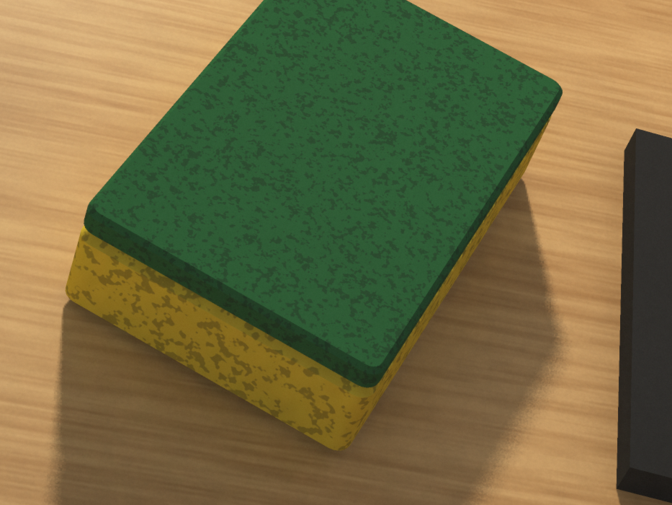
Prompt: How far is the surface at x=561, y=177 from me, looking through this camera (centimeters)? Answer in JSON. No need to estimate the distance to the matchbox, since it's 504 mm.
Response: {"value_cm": 47.9}

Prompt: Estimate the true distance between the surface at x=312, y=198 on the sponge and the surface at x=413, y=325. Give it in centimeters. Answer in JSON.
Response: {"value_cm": 3.3}

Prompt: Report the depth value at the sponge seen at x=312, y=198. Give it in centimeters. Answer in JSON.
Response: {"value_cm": 41.7}

